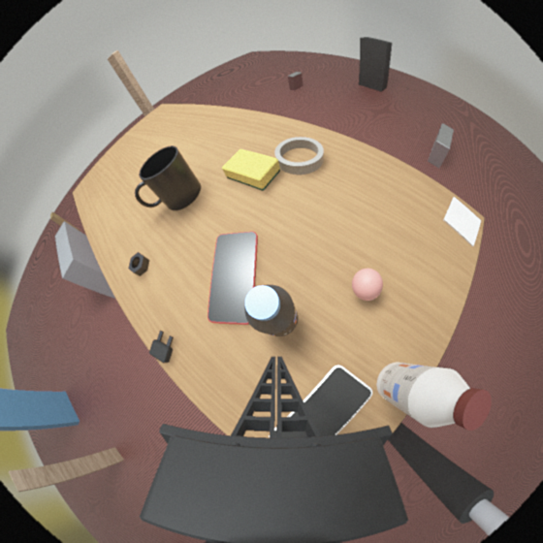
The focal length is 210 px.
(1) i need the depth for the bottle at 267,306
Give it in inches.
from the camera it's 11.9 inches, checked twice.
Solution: 11.9 inches
